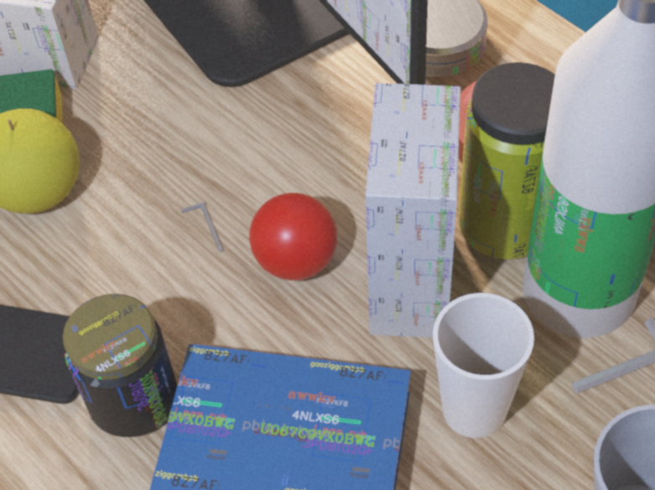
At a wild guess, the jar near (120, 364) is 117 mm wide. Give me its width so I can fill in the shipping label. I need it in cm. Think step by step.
Distance ≈ 81.7 cm
Edge pixels: (76, 384), (165, 345)
Apparent size = sqrt((165 - 76)^2 + (384 - 345)^2) = 97 px
Focal length ≈ 1230 px
Real size = distance * apparent size / focal length = 81.7 * 97 / 1230 = 6.4 cm
